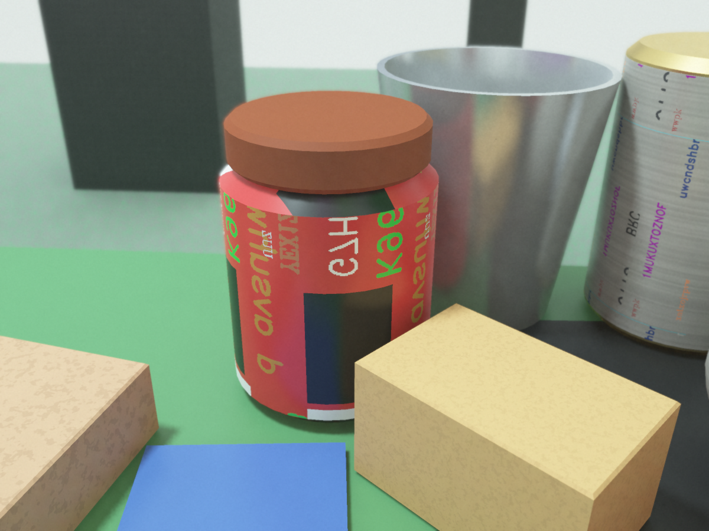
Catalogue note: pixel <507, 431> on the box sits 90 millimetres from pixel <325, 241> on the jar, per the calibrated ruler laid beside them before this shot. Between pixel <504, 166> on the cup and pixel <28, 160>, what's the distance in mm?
3804 millimetres
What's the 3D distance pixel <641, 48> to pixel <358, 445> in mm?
217 millimetres
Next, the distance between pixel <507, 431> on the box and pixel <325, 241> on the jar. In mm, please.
90 millimetres
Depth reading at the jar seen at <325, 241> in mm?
248 millimetres
